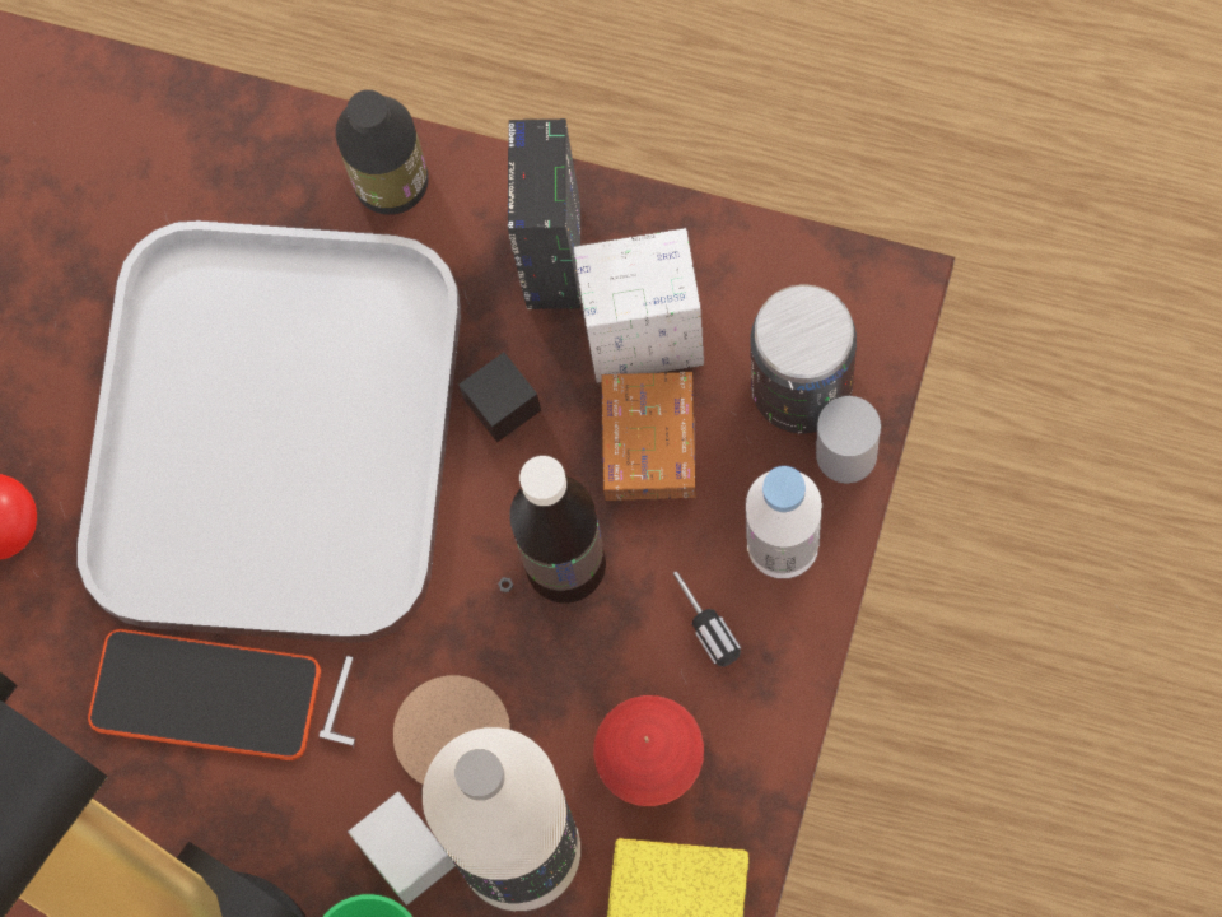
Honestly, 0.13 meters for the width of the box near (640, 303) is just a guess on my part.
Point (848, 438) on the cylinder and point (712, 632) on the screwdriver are 0.17 meters apart.
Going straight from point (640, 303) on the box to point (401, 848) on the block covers 0.42 meters.
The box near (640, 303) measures 0.08 meters across.
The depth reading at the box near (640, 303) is 2.06 meters.
